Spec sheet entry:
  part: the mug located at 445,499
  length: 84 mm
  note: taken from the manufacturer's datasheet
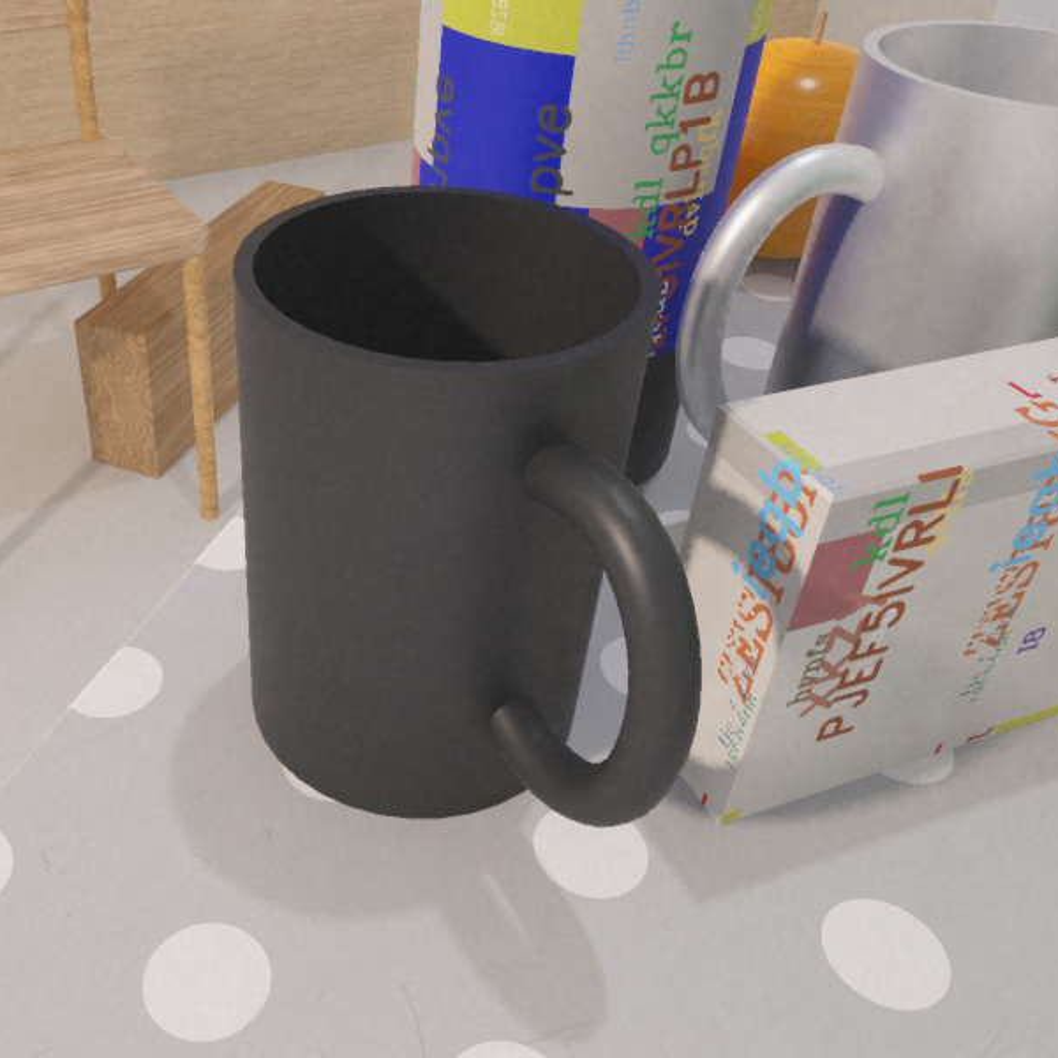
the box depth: 134 mm
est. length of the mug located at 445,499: 84 mm
